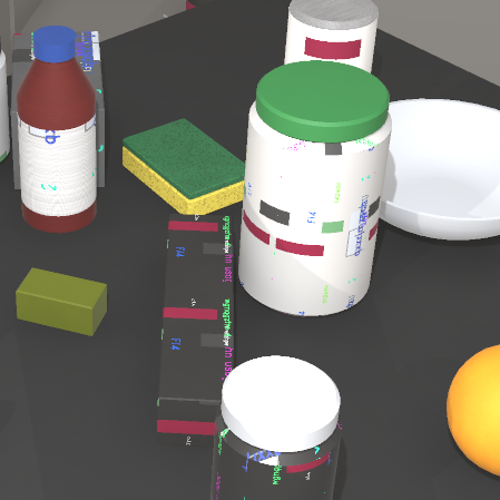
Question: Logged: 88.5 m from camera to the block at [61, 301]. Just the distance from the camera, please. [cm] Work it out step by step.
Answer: 88.5 m can't be right, so I'll go by the picture.
Real span ≈ 3.5 cm
Edge pixels: (55, 327), (66, 275)
Span in pixels = √((66 − 55)² + (327 − 275)²) = 53 px
Focal length ≈ 1330 px
Depth = focal length × real span / span in pixels = 1330 × 3.5 / 53 = 87.8 cm
